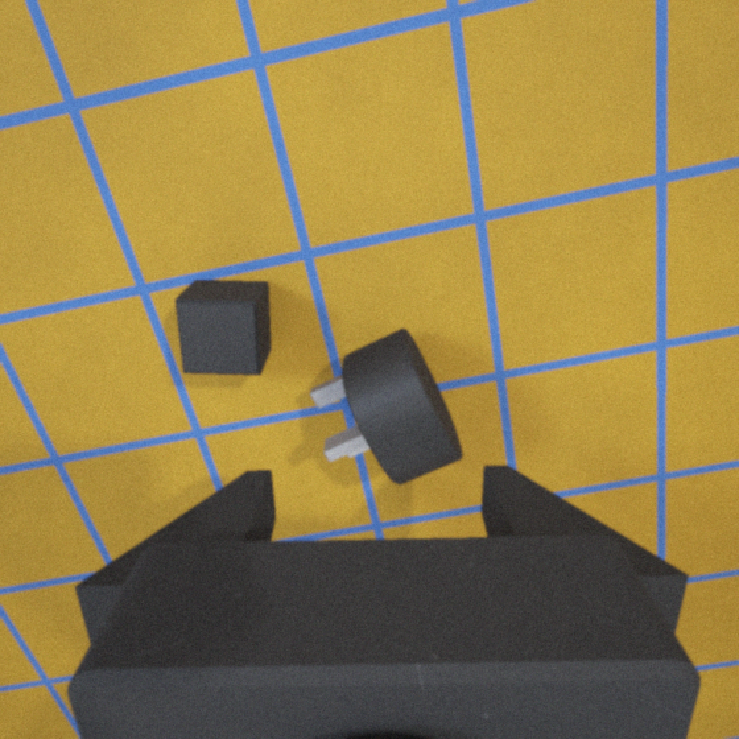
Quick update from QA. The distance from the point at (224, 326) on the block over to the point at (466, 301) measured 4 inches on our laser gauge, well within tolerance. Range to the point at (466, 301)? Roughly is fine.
10 inches
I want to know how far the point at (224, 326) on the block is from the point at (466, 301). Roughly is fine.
4 inches
